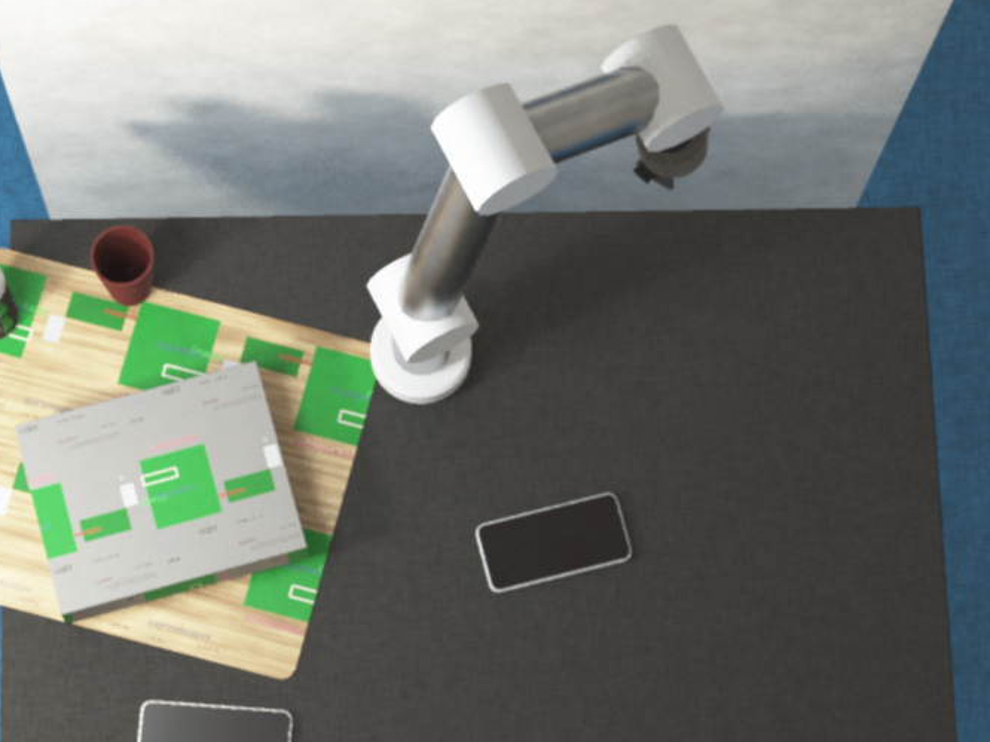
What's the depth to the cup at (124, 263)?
The camera is 3.43m from the cup at (124, 263).
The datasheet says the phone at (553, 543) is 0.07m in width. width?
Based on your figure, 0.07m.
